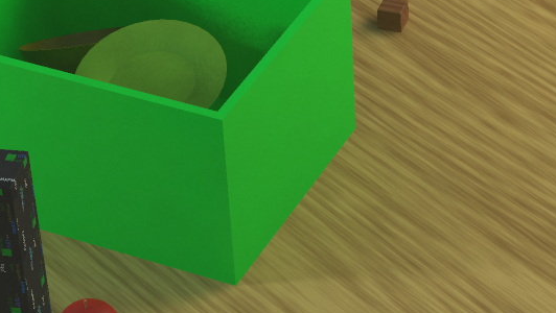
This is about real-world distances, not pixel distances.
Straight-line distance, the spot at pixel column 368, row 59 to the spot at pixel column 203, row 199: 1.4 ft.
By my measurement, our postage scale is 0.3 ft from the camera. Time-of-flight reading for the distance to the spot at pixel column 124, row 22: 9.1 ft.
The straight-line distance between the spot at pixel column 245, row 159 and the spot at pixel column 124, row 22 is 1.3 ft.
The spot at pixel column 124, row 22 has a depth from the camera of 9.1 ft.
